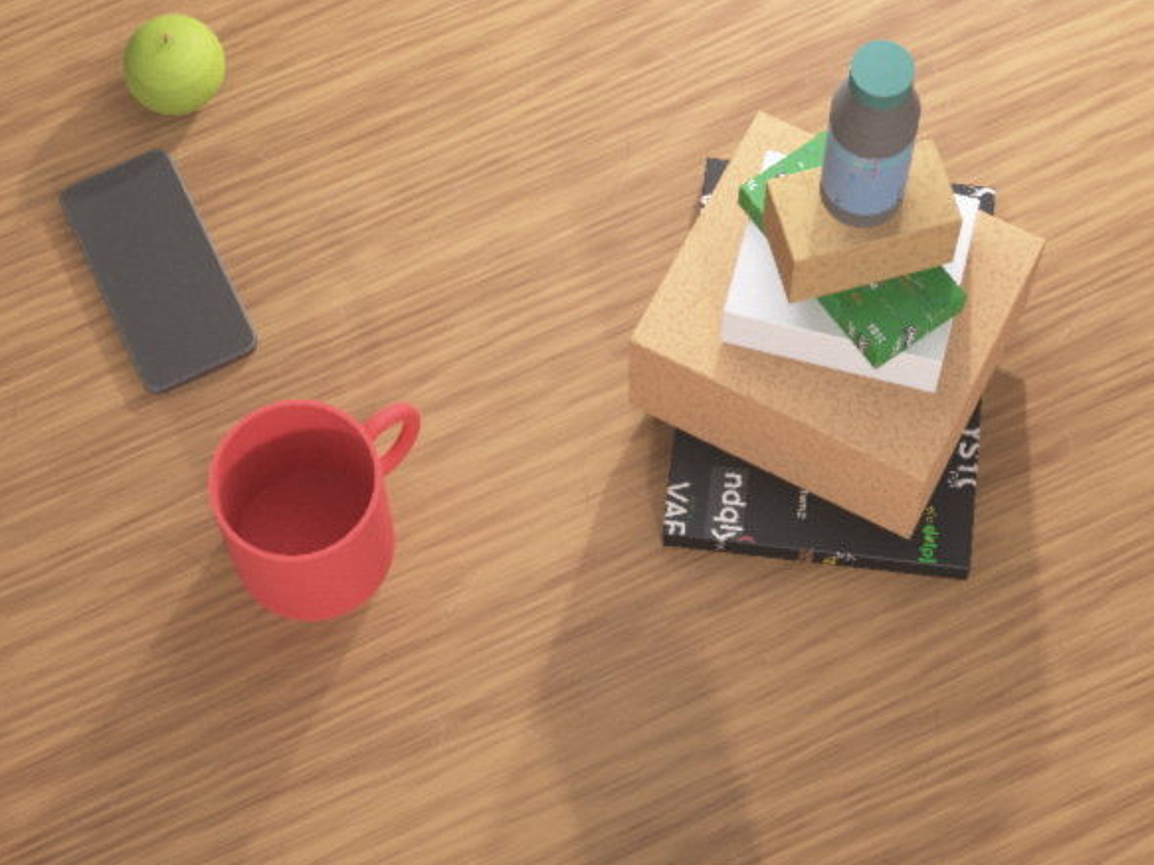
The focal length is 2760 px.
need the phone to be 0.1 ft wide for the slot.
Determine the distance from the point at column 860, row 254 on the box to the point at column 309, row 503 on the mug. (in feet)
1.2
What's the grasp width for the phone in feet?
0.2
